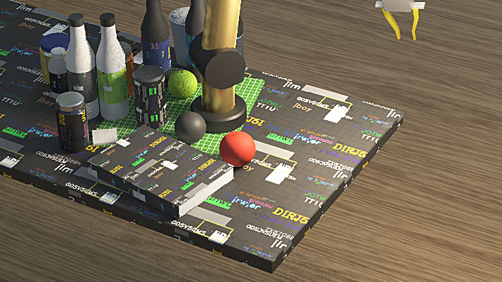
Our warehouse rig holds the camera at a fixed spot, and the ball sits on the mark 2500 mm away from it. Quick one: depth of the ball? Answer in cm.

250 cm

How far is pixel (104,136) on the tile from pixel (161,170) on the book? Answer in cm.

19 cm

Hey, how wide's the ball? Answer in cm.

6 cm

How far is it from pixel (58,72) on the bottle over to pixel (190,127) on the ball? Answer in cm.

33 cm

